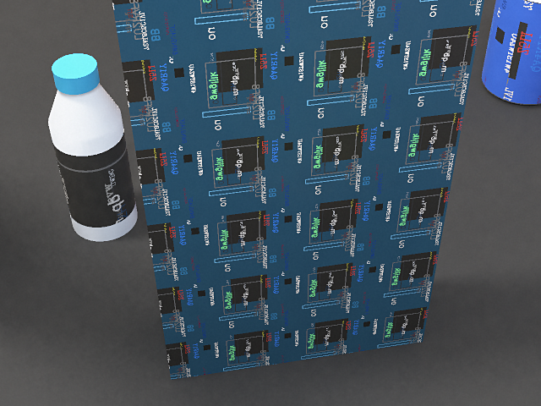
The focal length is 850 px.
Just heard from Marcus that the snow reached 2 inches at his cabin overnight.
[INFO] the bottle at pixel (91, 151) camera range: 23 inches
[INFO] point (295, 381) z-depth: 22 inches
